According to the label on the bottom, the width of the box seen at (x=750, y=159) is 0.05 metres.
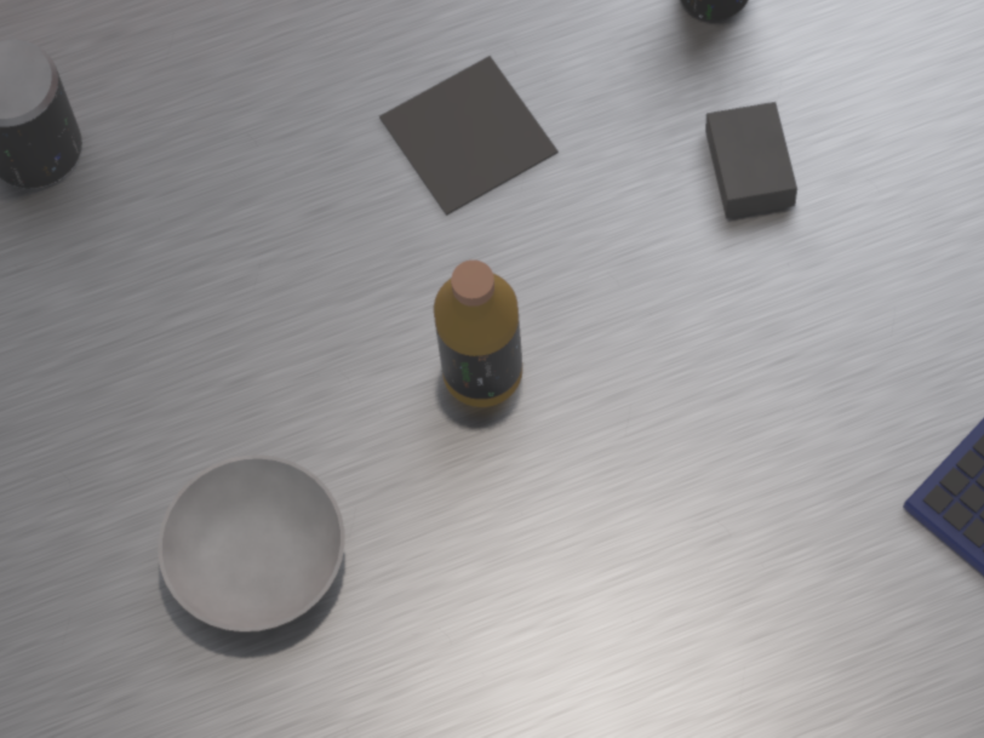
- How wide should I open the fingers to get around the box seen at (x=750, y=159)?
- 0.05 metres
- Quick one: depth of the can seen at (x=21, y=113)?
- 1.7 metres
